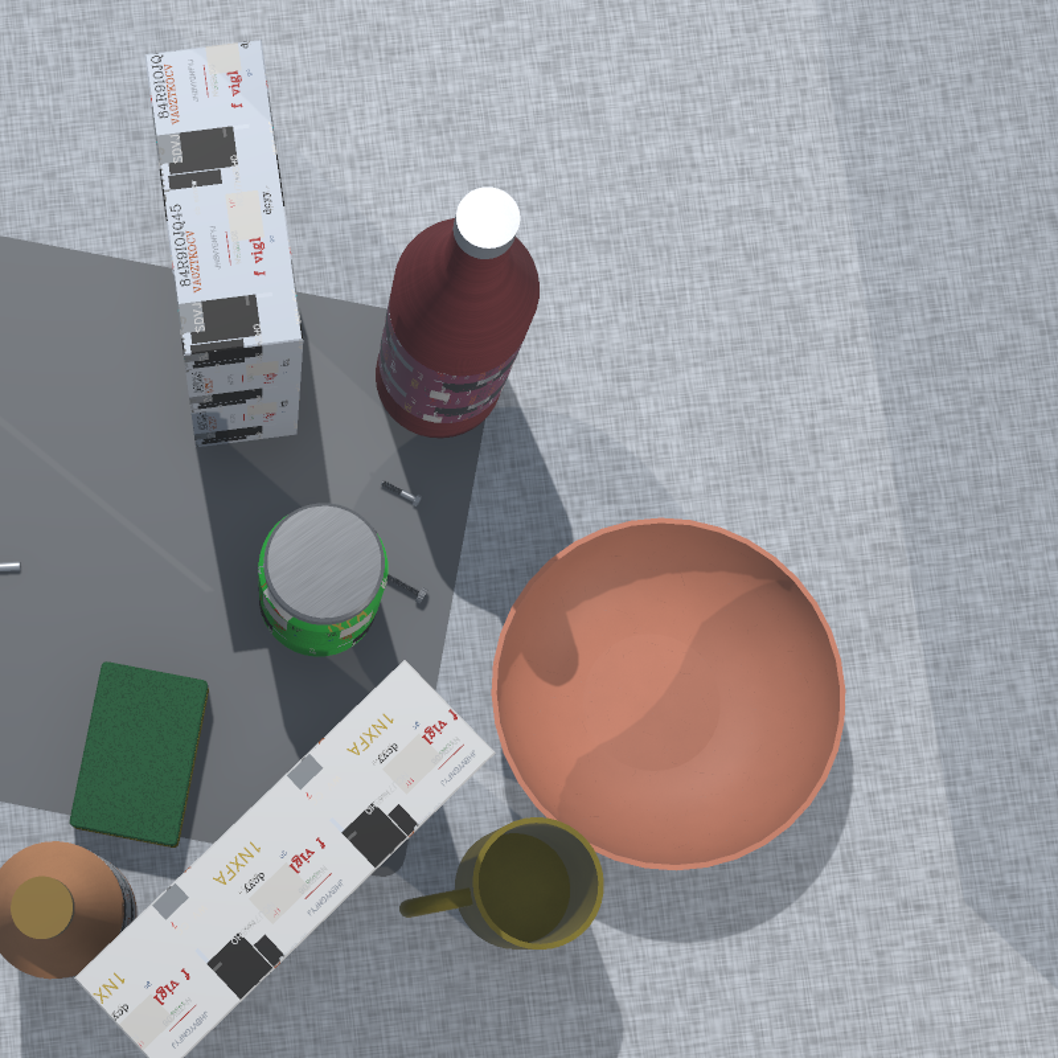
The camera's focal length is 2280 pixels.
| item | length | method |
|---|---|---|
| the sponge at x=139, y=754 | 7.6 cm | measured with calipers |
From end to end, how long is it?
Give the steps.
Actual span ≈ 7.6 cm (from the question)
Answer: 7.6 cm
